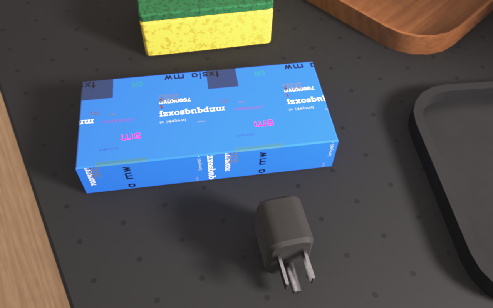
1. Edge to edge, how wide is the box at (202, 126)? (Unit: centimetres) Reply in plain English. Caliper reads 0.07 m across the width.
7 cm
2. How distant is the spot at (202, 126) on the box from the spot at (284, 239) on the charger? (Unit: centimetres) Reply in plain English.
It comes to 8.7 cm.
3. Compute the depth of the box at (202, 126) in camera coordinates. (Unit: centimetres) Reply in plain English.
27.5 cm.
